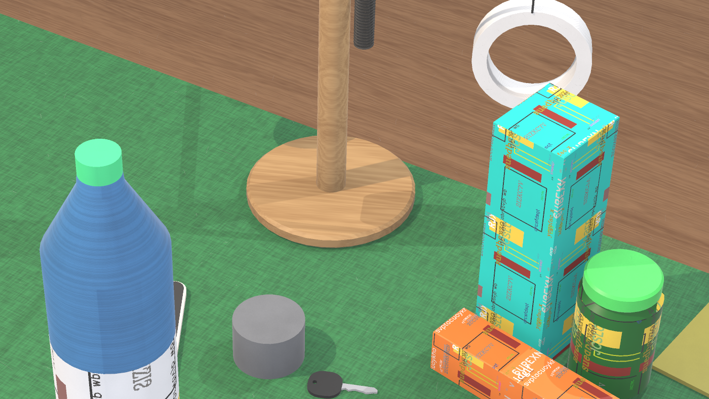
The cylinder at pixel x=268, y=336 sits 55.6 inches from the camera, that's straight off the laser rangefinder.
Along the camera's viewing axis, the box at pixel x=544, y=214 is 53 inches out.
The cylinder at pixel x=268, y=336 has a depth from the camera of 55.6 inches.
